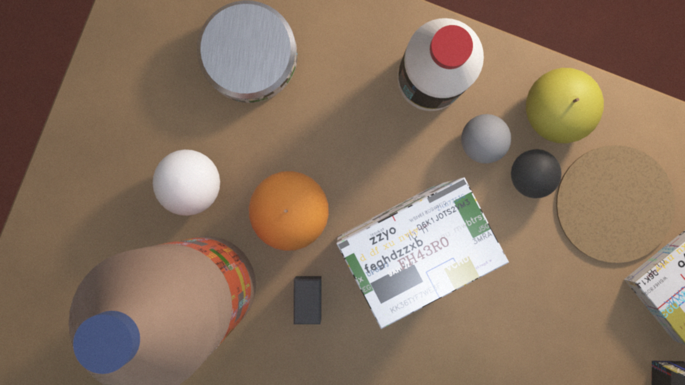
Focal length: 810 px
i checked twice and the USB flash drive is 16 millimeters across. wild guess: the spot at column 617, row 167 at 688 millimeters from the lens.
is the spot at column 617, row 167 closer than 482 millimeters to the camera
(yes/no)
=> No.
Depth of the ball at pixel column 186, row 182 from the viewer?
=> 664 millimeters.
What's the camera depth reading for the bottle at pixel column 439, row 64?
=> 586 millimeters.
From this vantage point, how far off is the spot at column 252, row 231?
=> 720 millimeters.
